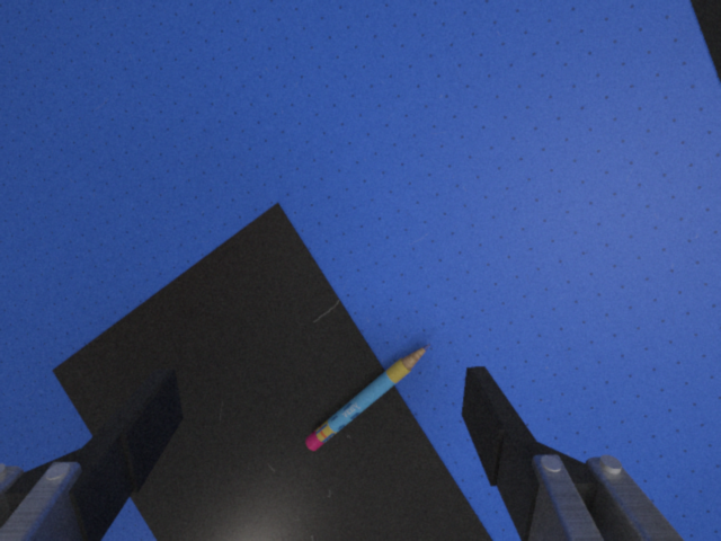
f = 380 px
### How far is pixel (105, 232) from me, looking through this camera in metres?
0.257 m.

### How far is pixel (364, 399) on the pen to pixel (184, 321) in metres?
0.129 m.

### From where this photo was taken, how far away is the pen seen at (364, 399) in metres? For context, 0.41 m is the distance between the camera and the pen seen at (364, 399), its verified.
0.41 m.

